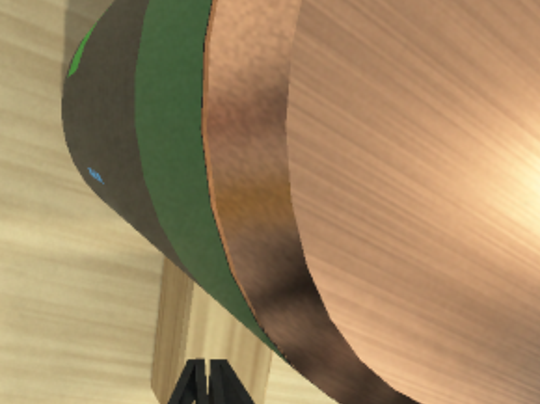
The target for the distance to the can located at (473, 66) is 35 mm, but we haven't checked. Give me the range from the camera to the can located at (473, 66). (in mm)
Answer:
41 mm
